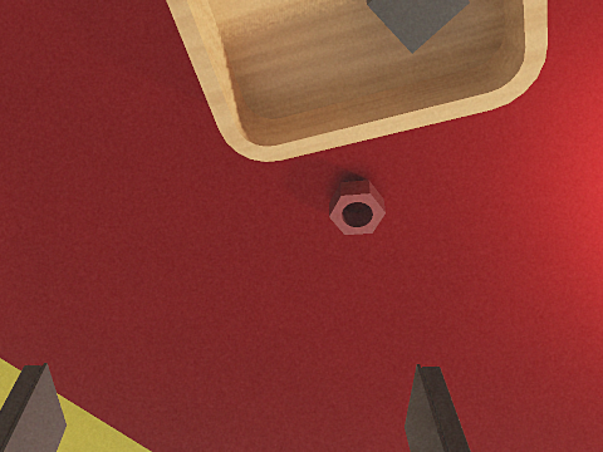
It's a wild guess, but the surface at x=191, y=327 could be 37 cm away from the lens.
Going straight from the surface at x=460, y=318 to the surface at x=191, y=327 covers 17.8 cm.
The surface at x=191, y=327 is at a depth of 36 cm.
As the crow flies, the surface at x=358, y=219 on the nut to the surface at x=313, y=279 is 5.7 cm.
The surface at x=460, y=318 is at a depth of 34.2 cm.
